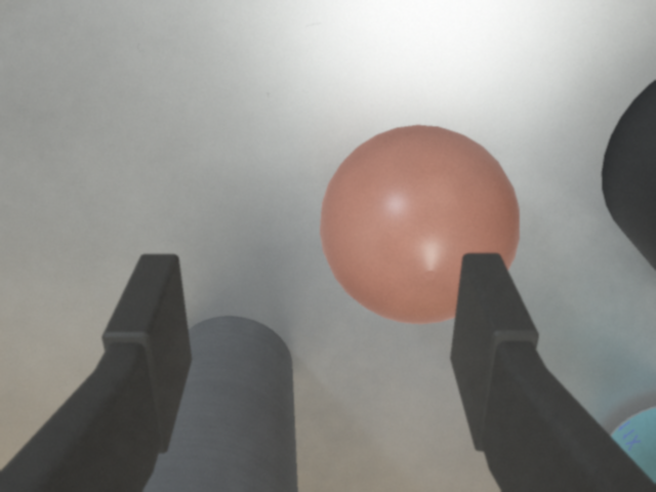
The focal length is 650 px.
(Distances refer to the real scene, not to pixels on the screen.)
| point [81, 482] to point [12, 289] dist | 20 cm |
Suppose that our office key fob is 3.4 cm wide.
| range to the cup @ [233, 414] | 21 cm |
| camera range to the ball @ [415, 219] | 17 cm |
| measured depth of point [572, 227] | 24 cm |
